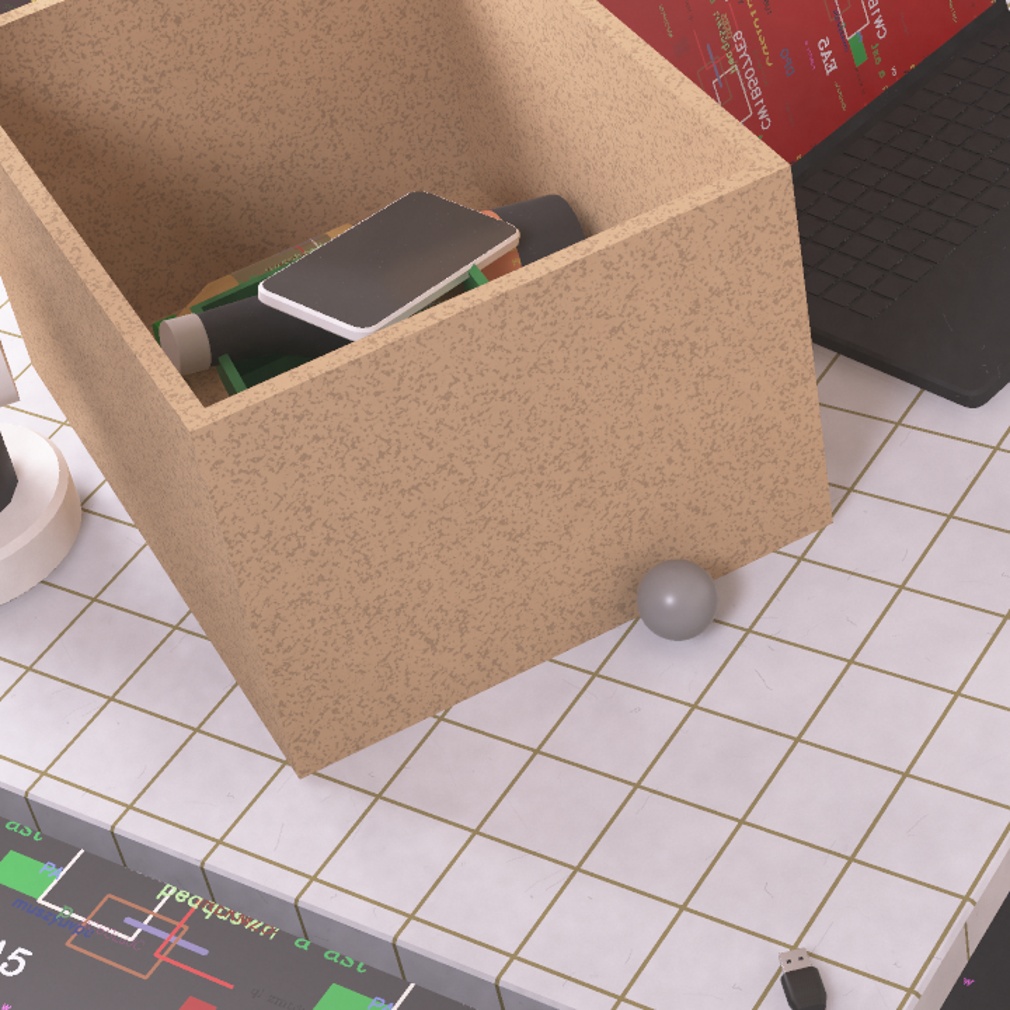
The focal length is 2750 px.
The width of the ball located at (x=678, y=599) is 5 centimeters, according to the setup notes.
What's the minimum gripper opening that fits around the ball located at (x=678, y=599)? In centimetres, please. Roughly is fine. 5
